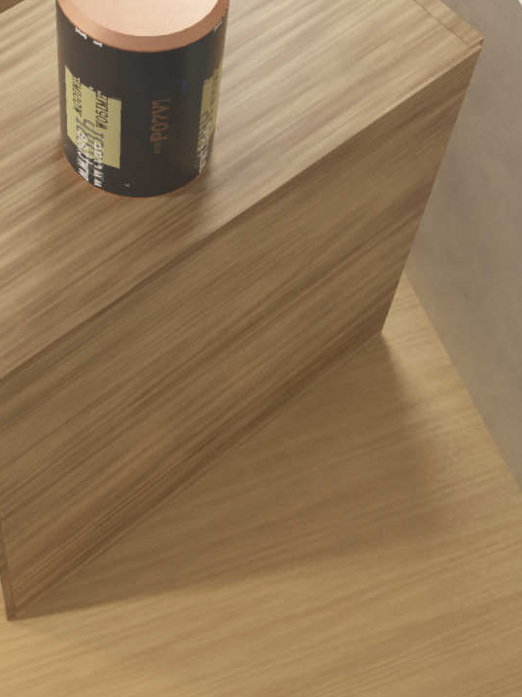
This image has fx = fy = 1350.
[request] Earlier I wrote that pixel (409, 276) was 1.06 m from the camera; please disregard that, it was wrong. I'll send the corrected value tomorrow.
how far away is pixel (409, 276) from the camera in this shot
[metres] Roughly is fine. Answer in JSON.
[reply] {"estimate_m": 1}
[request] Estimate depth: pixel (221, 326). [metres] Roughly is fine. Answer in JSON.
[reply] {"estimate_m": 0.73}
